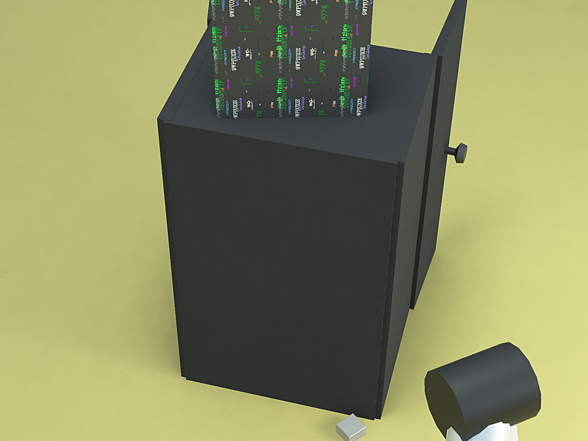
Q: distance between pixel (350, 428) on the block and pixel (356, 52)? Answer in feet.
1.7 ft

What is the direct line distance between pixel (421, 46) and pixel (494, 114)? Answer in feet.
0.7 ft

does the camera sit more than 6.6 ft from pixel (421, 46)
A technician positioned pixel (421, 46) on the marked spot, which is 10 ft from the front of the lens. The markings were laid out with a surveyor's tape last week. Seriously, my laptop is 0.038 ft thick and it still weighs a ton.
yes

